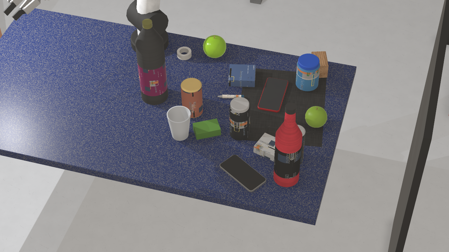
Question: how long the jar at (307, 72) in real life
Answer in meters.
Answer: 0.12

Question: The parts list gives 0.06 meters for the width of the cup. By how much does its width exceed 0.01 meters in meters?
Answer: 0.05

